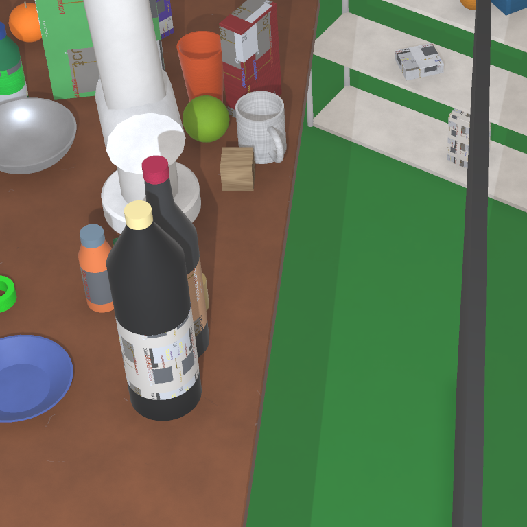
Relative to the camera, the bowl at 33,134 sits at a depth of 2.28 metres.
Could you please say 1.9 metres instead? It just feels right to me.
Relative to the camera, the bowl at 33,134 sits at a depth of 2.28 metres.
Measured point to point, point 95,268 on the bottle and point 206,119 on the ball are 0.34 metres apart.
